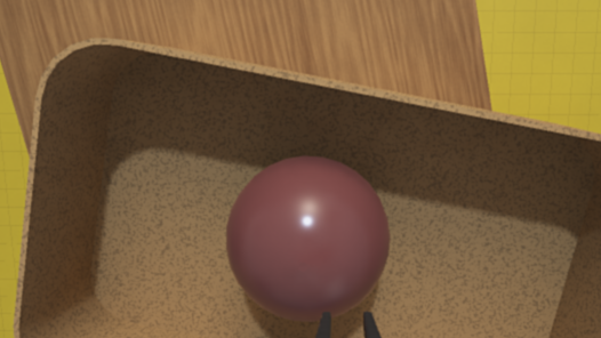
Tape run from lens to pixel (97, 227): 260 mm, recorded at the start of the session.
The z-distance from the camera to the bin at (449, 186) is 244 mm.
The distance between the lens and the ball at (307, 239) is 184 mm.
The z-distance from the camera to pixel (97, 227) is 260 mm.
